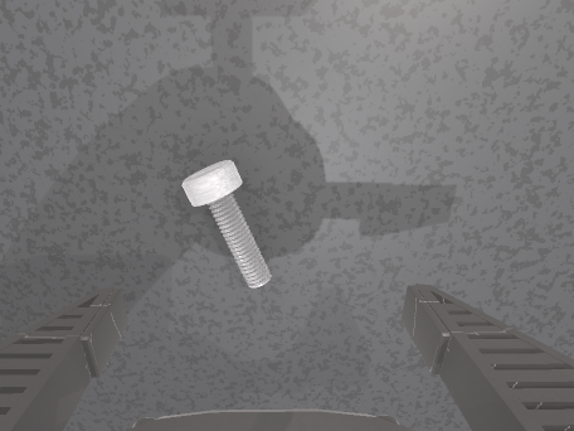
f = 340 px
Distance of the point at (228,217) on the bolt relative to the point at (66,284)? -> About 10.1 centimeters.
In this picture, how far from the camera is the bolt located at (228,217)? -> About 13.7 centimeters.
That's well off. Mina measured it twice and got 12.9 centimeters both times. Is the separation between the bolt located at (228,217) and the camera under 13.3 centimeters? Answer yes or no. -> Yes.
